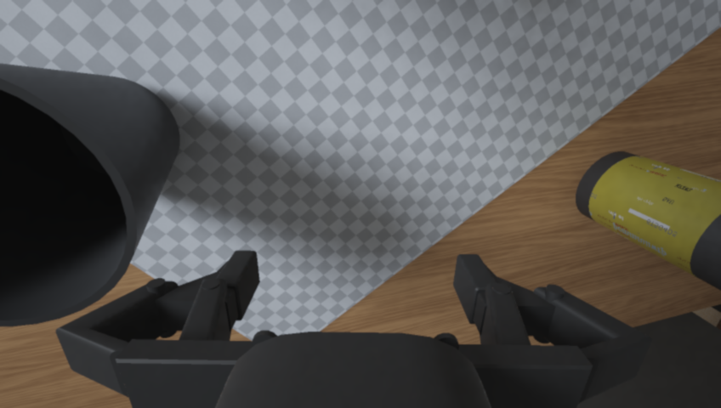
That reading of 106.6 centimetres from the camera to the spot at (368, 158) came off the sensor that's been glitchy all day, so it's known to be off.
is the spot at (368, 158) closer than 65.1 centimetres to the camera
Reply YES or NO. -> YES
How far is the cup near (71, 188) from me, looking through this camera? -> 18.1 centimetres
